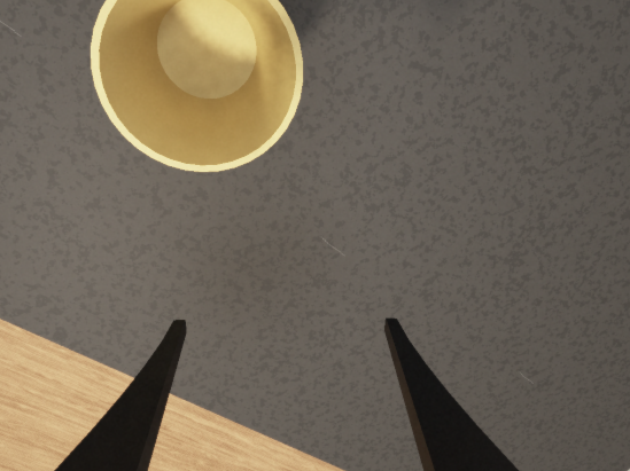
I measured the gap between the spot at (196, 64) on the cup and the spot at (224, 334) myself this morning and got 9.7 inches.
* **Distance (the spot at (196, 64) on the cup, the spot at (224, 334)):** 9.7 inches
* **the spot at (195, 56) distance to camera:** 13.3 inches
